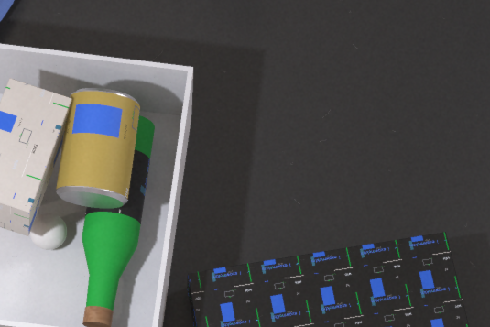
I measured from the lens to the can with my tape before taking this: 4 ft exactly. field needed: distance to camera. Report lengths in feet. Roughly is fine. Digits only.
4

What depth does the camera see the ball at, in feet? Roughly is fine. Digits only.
4

